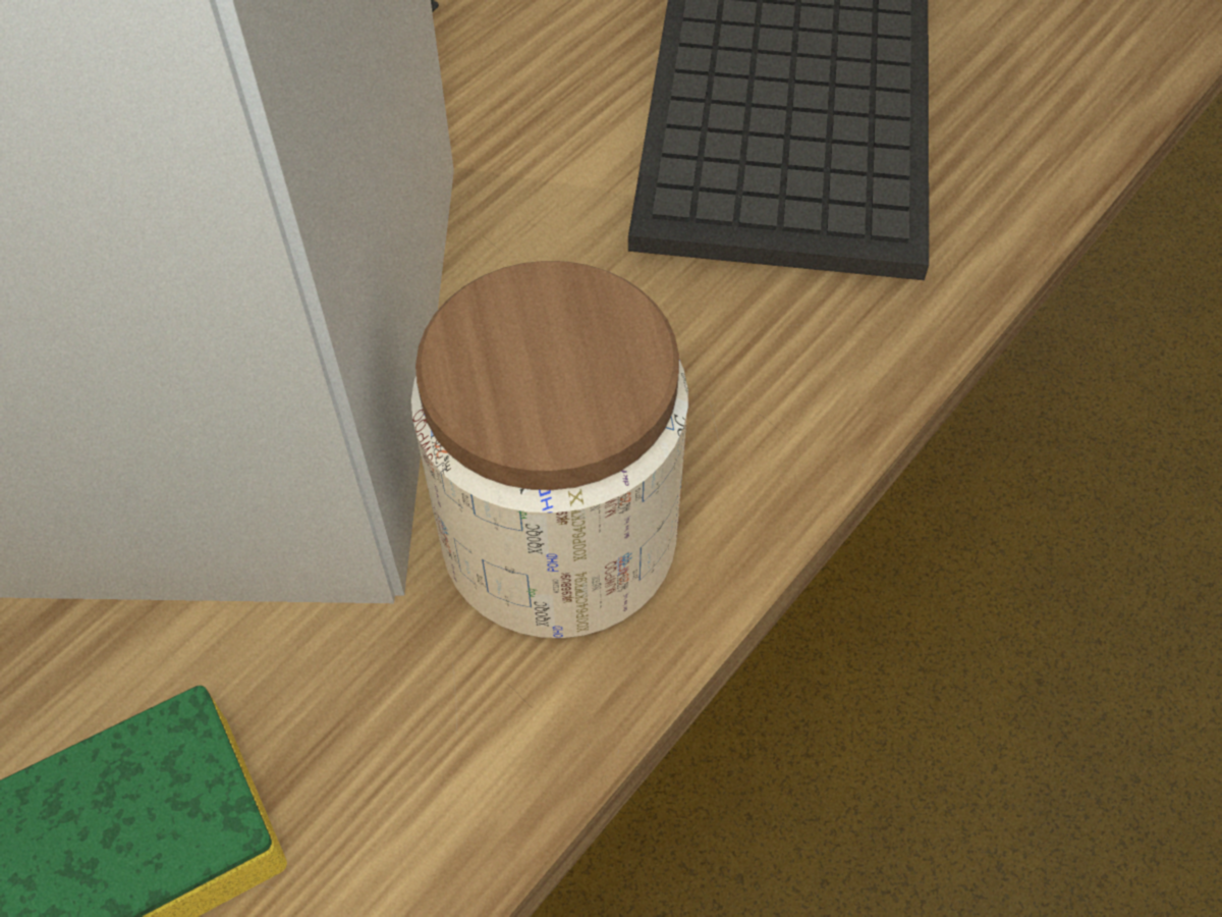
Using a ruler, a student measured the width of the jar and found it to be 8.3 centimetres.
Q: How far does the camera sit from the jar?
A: Around 38.3 centimetres
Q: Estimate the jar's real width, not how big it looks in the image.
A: 8.3 centimetres
